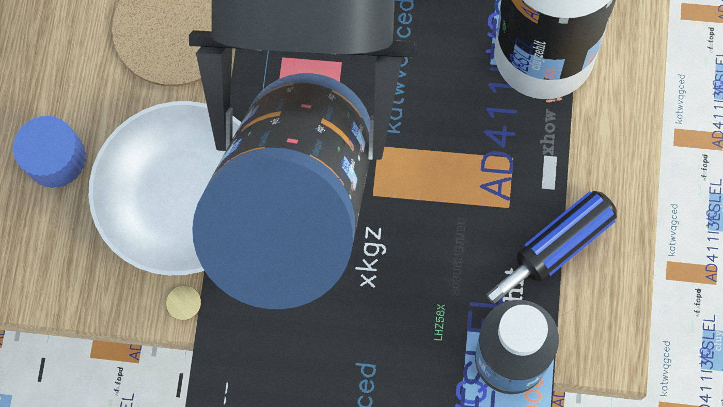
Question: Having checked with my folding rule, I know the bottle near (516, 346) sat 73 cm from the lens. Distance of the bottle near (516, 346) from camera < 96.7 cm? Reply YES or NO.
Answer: YES

